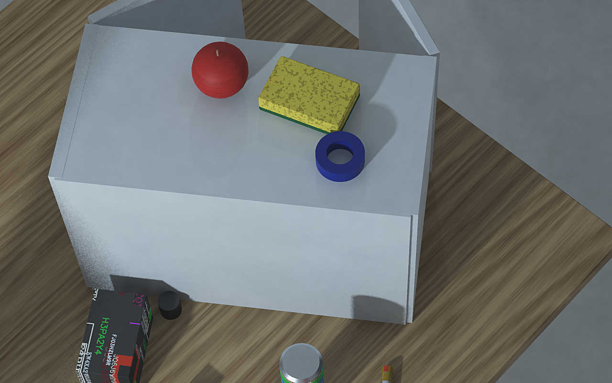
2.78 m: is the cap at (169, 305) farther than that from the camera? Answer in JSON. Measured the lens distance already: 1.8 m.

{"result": false}

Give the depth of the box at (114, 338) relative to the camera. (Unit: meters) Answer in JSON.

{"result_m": 1.74}

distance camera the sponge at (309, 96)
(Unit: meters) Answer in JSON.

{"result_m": 1.63}

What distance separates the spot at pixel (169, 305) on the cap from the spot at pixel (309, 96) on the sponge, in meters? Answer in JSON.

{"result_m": 0.32}

